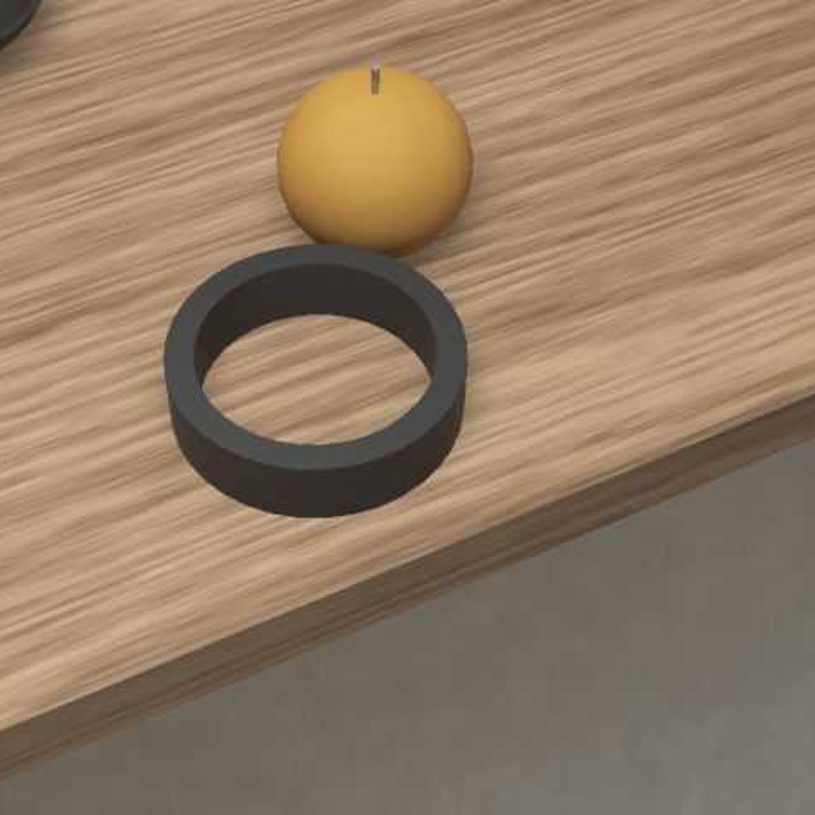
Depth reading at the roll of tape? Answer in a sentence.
The roll of tape sits about 53.2 cm away.
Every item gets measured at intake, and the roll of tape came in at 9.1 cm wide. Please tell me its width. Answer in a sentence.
The stated value is 9.1 cm.
